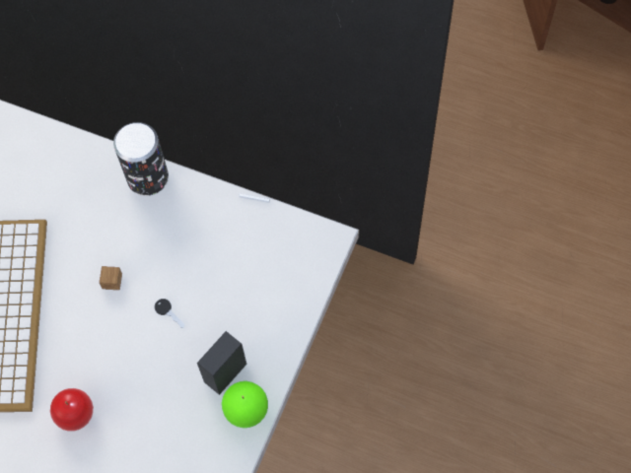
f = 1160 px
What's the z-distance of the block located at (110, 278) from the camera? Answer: 1.72 metres.
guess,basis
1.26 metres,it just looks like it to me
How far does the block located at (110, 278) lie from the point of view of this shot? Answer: 1.72 metres.
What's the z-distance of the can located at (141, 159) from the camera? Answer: 1.69 metres.
